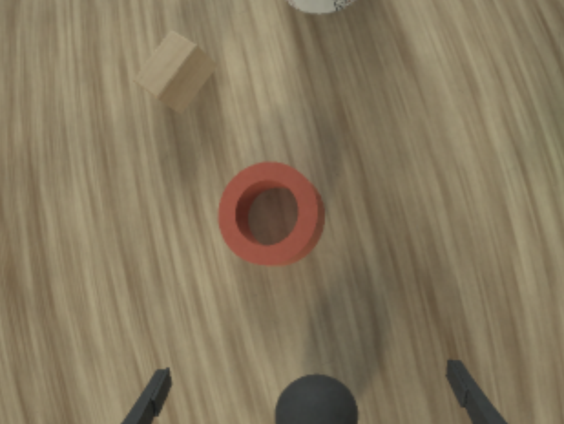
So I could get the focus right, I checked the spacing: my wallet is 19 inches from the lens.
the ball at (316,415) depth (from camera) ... 8 inches.
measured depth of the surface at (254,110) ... 10 inches.
